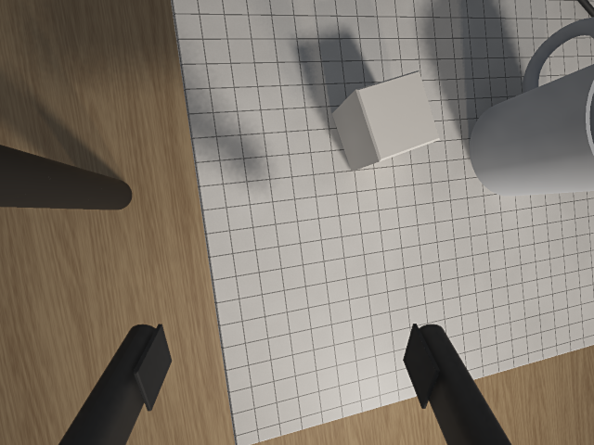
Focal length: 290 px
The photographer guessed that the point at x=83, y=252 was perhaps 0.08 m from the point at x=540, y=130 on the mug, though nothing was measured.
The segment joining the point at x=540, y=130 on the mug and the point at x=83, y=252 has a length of 1.007 m.
